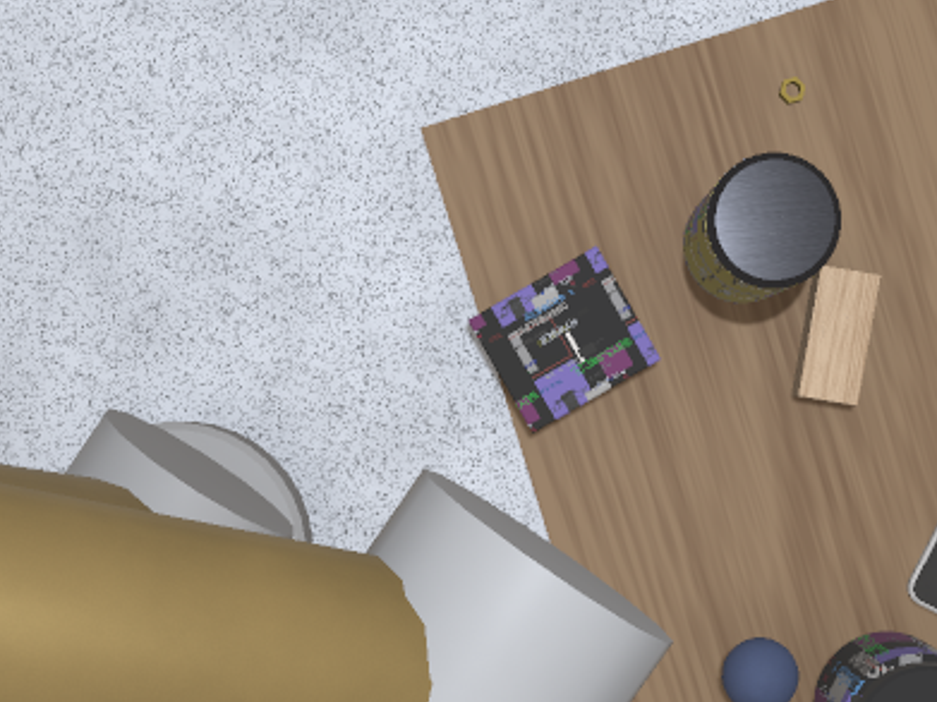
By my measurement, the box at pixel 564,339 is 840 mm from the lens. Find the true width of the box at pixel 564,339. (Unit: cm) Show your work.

Distance ≈ 84.0 cm (as stated)
Endpoints: (502, 375), (628, 302)
Size in the image = sqrt((628 - 502)^2 + (375 - 302)^2) = 146 px
Focal length ≈ 1530 px
Physical size = distance * size in the image / focal length = 84.0 * 146 / 1530 = 8.0 cm
